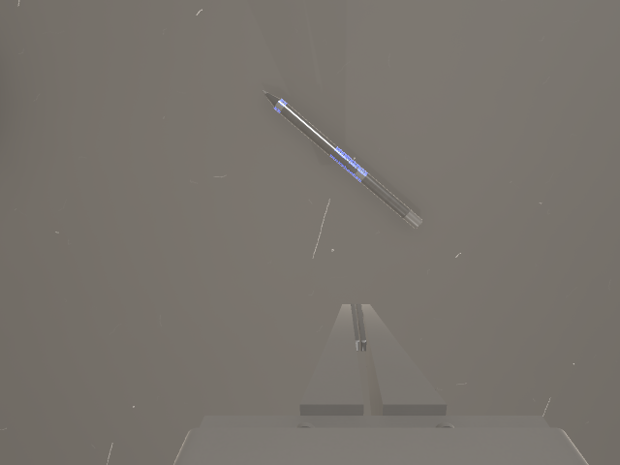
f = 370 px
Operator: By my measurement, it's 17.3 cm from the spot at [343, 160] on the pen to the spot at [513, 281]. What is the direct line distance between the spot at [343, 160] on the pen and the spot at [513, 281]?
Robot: 17.3 cm
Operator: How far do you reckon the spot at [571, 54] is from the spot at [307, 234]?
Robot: 24.3 cm
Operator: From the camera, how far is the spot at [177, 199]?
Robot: 28.2 cm
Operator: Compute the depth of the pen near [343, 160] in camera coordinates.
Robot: 27.1 cm
